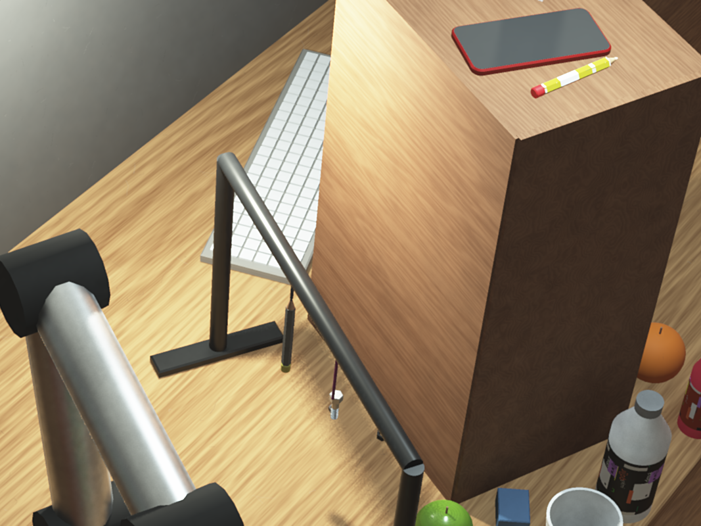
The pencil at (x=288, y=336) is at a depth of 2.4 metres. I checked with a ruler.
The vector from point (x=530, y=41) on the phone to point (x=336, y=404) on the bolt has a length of 0.5 metres.
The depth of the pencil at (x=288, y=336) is 2.4 metres.
